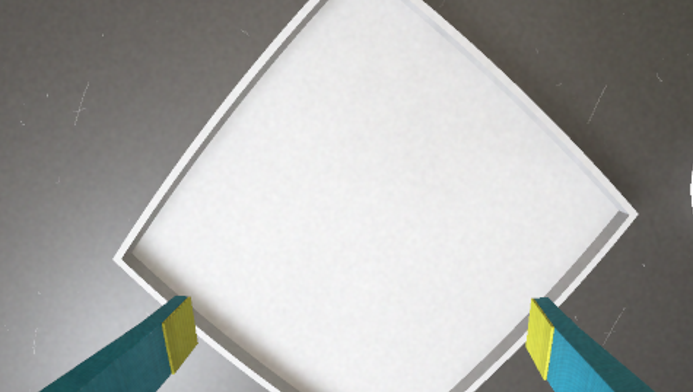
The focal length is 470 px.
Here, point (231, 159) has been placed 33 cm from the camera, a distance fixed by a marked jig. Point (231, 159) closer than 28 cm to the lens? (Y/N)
N
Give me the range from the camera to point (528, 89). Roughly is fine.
31 cm
